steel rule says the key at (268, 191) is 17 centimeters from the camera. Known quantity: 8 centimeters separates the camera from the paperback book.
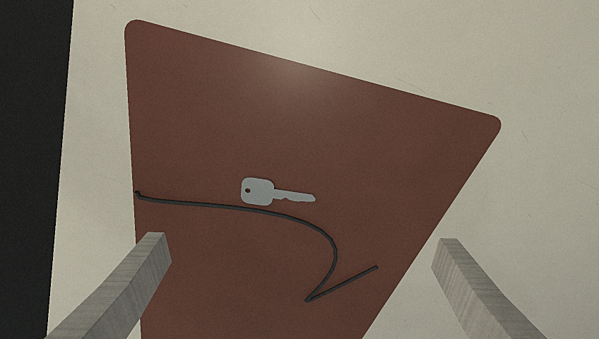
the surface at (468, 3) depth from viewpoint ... 12 centimeters.
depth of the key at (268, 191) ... 17 centimeters.
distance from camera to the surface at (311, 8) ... 12 centimeters.
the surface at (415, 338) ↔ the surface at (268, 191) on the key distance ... 20 centimeters.
